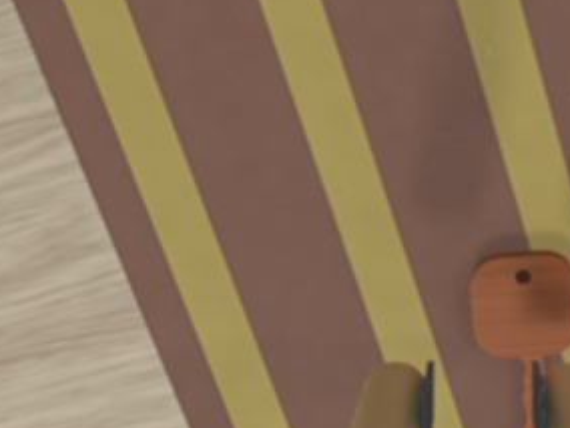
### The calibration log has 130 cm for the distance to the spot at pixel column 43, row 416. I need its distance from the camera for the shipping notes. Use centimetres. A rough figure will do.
The camera is 130 cm from the spot at pixel column 43, row 416.

